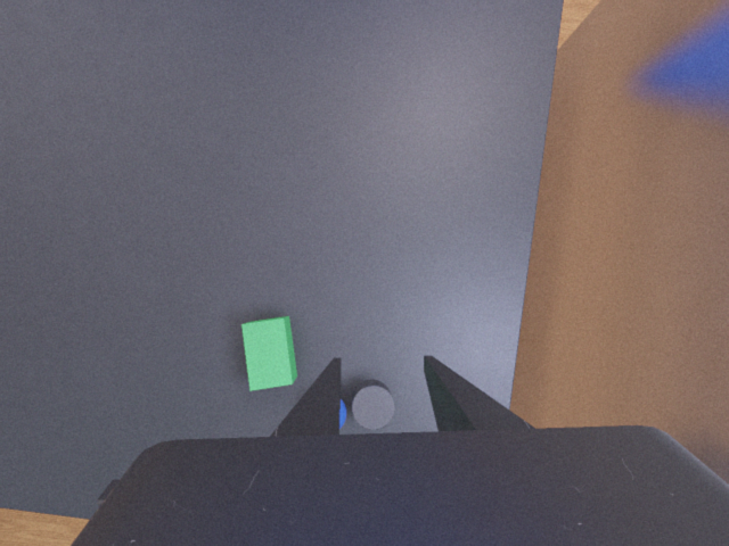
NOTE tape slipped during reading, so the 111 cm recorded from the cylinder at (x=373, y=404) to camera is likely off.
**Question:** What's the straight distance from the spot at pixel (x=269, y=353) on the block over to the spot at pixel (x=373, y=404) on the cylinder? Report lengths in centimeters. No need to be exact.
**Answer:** 12 cm

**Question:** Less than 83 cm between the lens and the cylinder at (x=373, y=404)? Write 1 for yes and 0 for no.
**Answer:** 1

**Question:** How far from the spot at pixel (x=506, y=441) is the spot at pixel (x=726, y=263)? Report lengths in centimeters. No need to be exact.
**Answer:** 64 cm

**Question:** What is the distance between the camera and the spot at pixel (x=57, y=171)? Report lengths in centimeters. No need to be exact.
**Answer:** 39 cm

